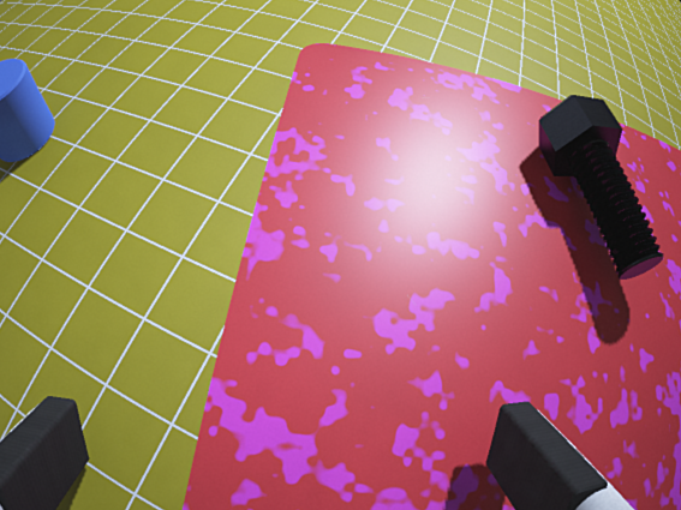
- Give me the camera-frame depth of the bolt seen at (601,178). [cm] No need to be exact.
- ~13 cm
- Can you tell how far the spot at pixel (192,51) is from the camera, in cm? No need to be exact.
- ~17 cm
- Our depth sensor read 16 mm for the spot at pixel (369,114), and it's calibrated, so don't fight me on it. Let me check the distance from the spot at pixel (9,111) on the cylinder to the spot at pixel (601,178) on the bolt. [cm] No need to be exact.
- ~21 cm
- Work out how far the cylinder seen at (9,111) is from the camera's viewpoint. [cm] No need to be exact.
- ~11 cm
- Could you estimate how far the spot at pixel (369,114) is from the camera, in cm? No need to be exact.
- That 16 mm doesn't fit this picture. I'd estimate 16 cm.
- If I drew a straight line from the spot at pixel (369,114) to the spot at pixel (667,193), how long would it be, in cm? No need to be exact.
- ~16 cm
